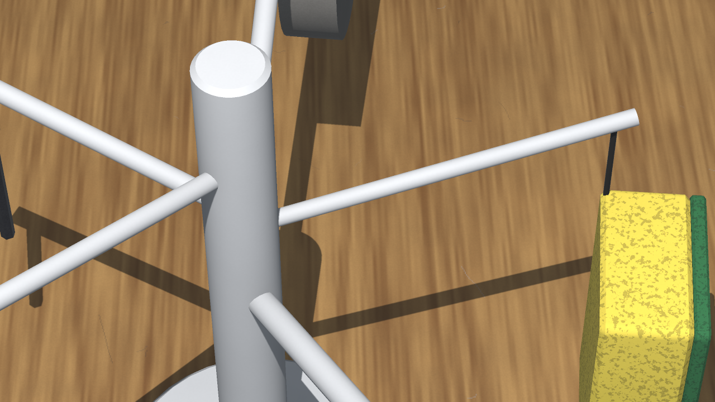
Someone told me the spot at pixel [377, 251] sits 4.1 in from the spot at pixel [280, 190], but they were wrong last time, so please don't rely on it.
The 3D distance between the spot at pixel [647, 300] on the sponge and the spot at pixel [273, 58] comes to 13.7 in.
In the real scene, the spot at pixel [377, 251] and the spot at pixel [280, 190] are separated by 2.4 in, point to point.
